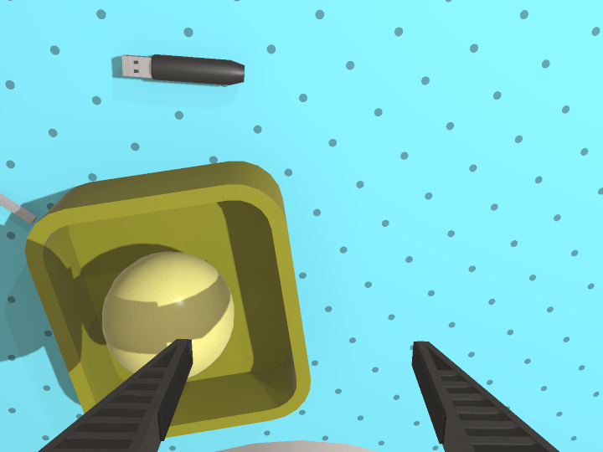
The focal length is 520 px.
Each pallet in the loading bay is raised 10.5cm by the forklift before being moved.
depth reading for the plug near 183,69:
21.3cm
